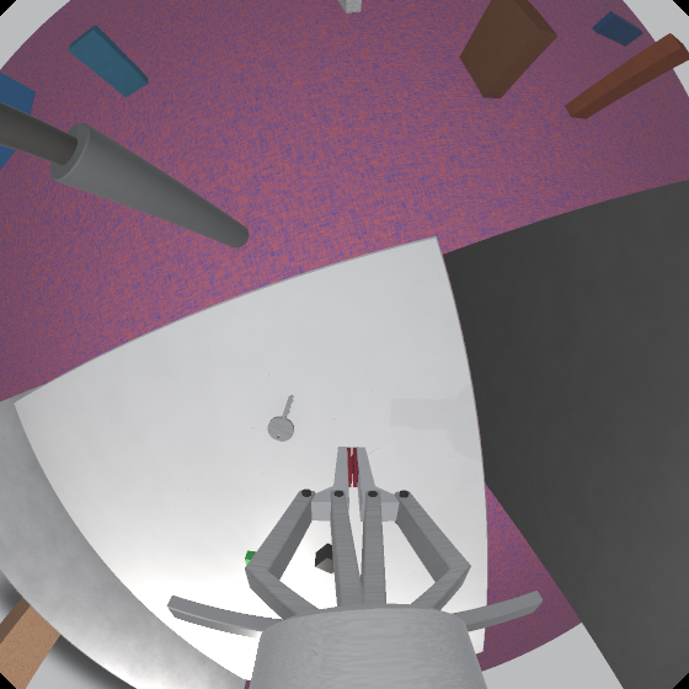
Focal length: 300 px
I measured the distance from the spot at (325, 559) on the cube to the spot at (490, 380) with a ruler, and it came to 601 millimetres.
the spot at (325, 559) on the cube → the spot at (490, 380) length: 601 millimetres
